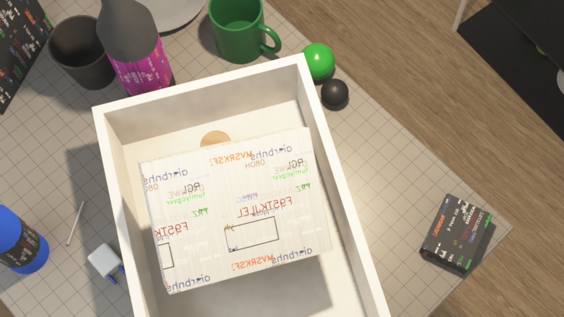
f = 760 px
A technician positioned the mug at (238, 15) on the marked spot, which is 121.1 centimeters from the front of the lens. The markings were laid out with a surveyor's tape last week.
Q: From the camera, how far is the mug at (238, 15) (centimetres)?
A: 121.1 centimeters
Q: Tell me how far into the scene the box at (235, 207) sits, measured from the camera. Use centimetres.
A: 93.6 centimeters
